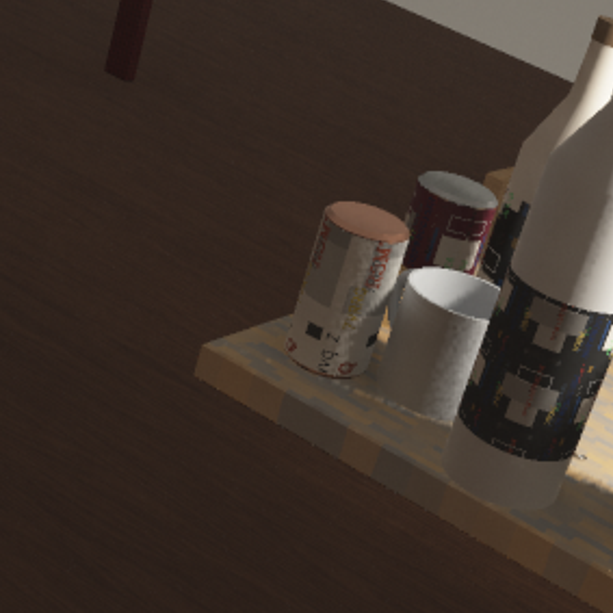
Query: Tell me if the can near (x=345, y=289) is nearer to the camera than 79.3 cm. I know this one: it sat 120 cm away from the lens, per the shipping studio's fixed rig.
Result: No
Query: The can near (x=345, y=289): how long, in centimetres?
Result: 15.3 cm
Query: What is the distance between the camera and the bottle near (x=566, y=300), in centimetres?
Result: 106.1 cm
